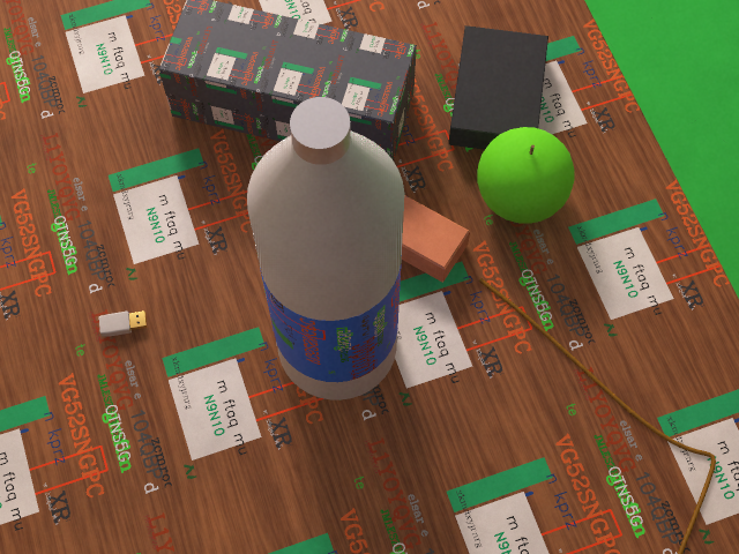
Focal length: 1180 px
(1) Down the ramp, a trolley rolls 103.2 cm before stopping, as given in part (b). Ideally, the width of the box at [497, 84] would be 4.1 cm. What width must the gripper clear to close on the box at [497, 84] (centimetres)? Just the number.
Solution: 6.6
